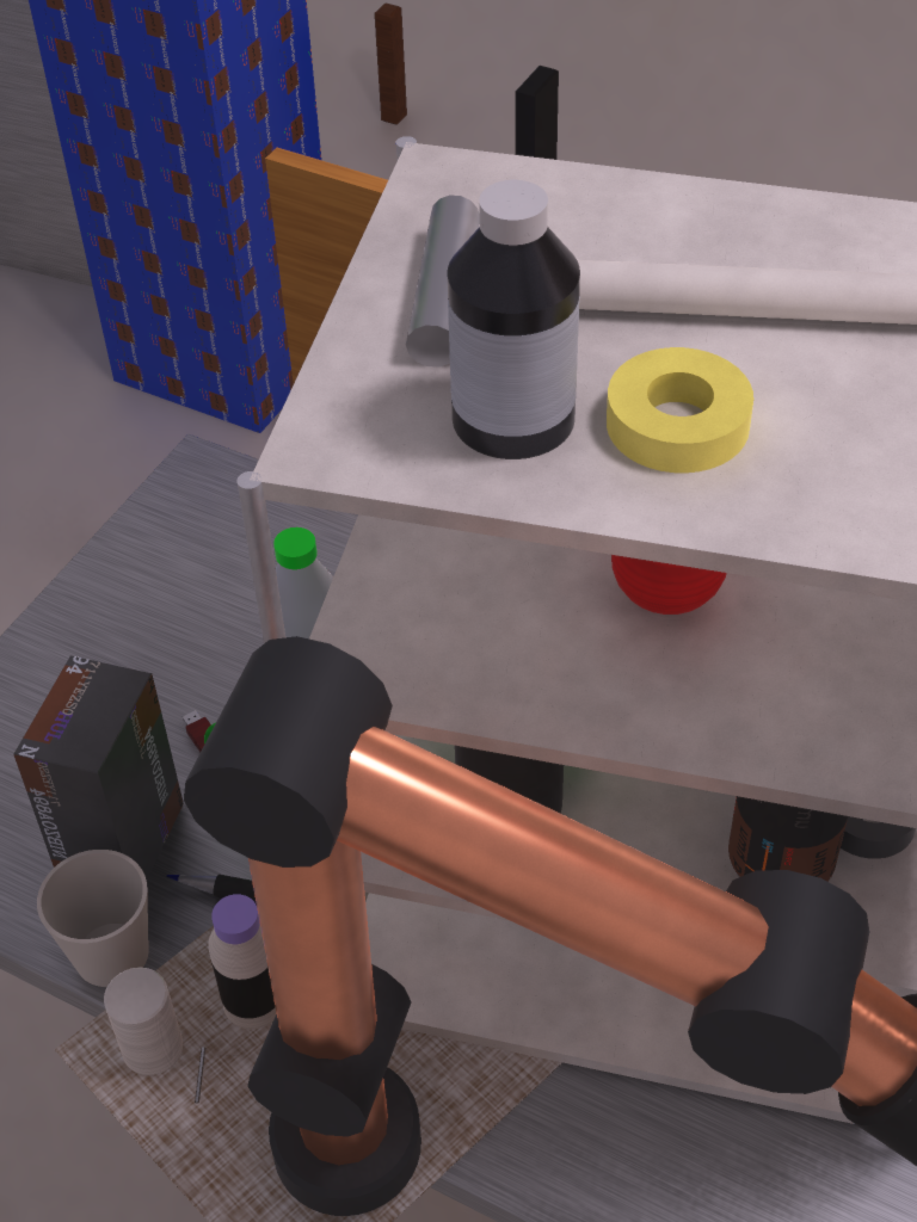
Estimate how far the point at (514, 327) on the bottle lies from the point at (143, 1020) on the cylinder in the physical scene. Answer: 577mm
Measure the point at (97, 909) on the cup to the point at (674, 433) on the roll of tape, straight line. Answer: 639mm
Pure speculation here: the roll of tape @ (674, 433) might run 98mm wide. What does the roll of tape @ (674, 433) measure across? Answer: 68mm
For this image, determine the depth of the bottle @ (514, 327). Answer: 769mm
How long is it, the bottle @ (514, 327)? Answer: 133mm
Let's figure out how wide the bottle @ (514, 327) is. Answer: 58mm
